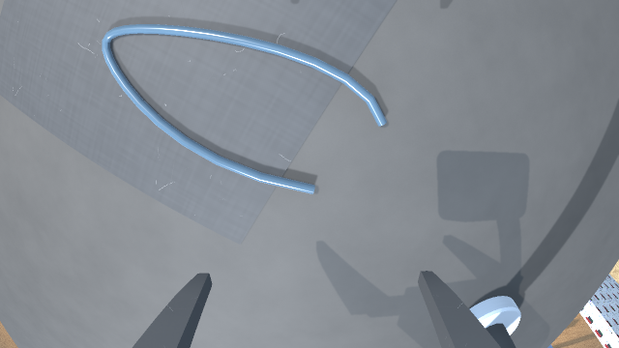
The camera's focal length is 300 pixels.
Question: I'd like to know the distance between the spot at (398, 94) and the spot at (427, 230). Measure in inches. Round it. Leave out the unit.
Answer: 5

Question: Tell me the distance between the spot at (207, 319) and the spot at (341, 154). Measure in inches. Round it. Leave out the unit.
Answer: 9

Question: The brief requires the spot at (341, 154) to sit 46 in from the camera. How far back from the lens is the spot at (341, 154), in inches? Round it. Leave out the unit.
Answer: 8

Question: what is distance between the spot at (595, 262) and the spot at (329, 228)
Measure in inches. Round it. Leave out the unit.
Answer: 15

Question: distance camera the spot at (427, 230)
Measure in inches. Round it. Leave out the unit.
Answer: 9

